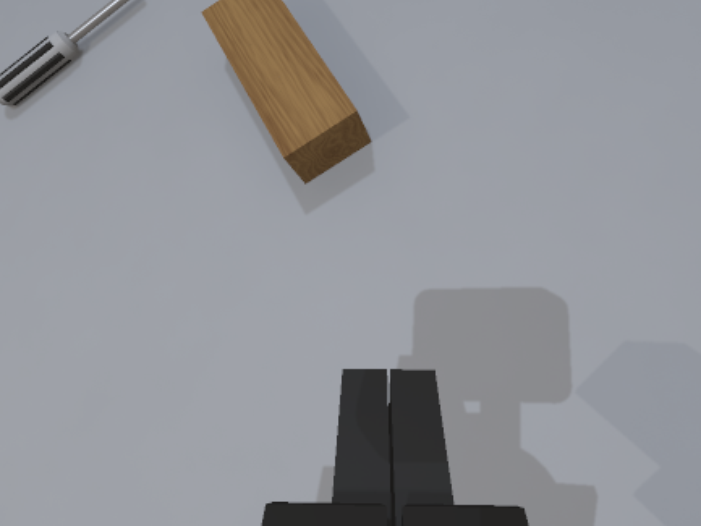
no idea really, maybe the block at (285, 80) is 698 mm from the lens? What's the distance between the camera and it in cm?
~24.5 centimetres
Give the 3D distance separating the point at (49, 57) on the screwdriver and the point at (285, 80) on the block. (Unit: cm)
~18.9 centimetres
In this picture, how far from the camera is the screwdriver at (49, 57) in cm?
~32.5 centimetres
